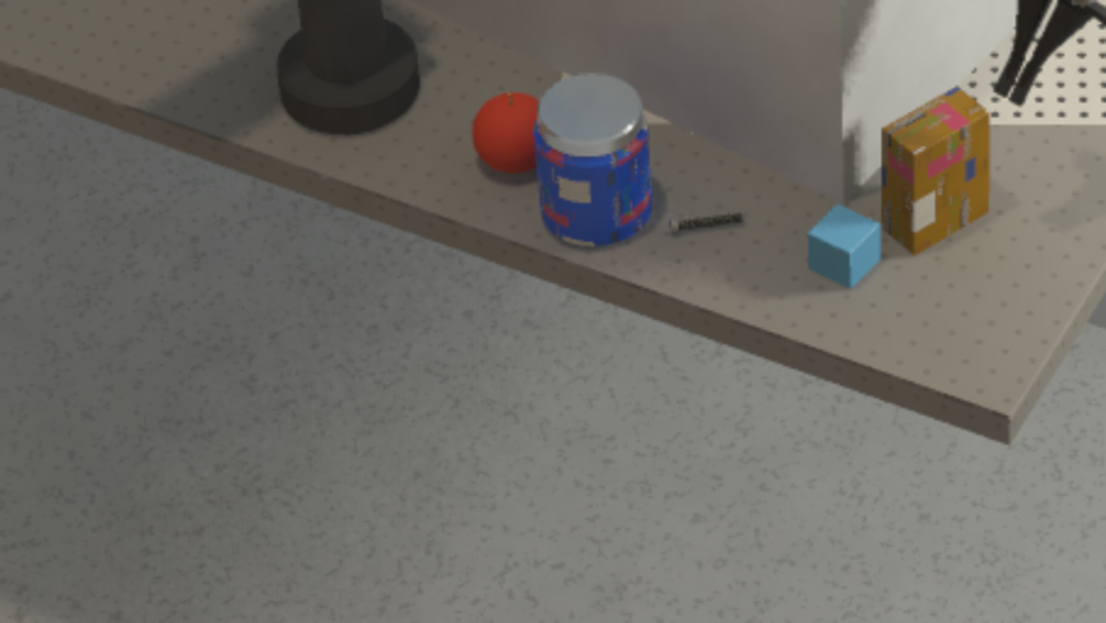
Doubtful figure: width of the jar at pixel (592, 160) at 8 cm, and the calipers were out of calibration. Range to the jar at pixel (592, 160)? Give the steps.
Physical size ≈ 7.7 cm
Edges: (538, 163), (648, 156)
Size in pixels = √((648 - 538)² + (163 - 156)²) = 110 px
Focal length ≈ 4020 px
Distance = focal length × physical size / size in pixels = 4020 × 7.7 / 110 = 281.4 cm
